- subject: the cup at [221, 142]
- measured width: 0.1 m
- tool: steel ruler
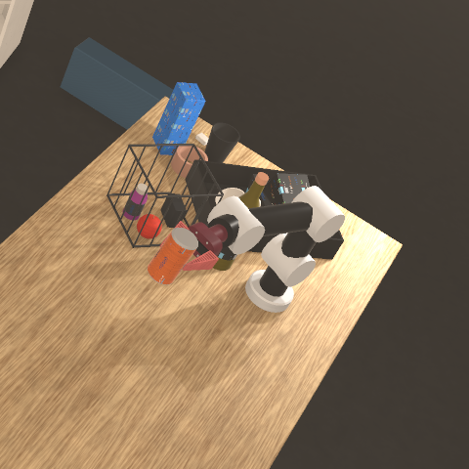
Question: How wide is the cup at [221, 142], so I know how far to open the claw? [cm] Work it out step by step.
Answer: Actual size = 10.0 cm (your figure)
No estimate is needed, so the answer is 10.0 cm.
